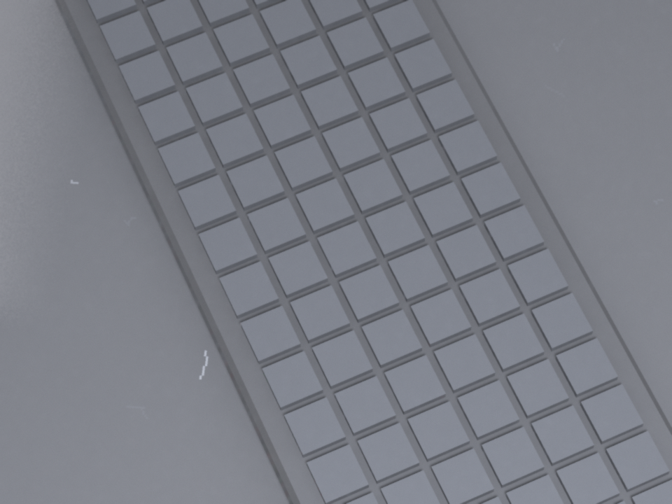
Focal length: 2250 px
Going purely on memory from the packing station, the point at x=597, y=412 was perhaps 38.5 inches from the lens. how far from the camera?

30.5 inches

